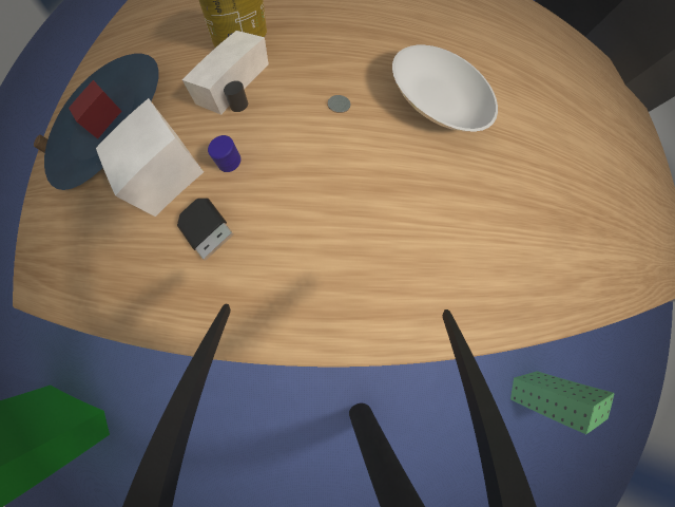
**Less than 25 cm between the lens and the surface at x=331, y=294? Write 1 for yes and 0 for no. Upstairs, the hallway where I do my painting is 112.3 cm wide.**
1

